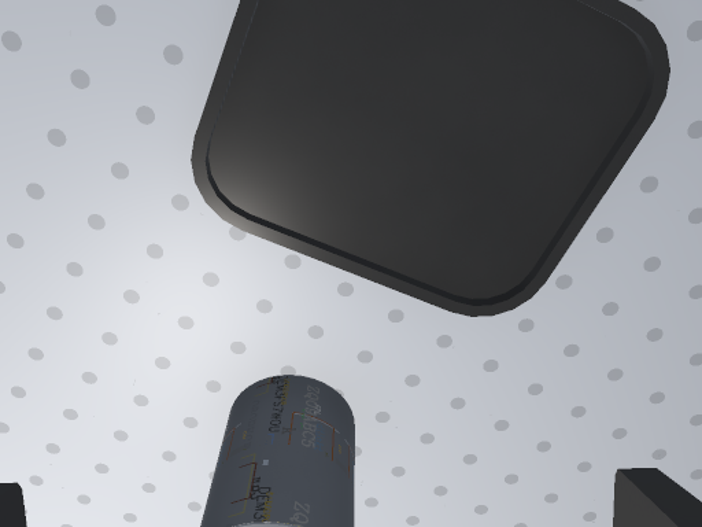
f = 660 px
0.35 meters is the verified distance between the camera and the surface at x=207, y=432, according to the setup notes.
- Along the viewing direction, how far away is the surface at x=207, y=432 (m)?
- 0.35 meters.
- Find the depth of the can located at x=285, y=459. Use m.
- 0.28 meters.
